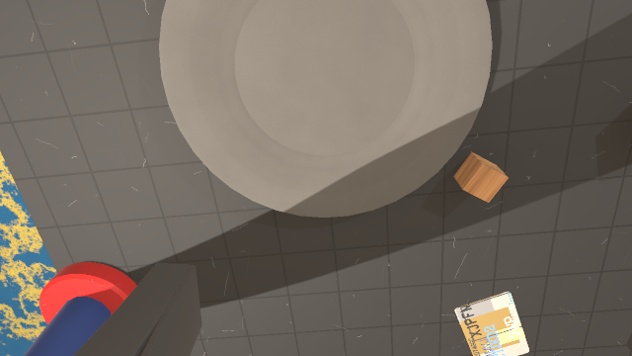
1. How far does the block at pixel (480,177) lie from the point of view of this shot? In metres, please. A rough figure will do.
0.3 m
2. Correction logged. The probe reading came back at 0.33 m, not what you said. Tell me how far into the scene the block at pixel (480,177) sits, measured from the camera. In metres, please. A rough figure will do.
0.33 m
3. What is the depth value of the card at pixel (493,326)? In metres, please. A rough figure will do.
0.43 m
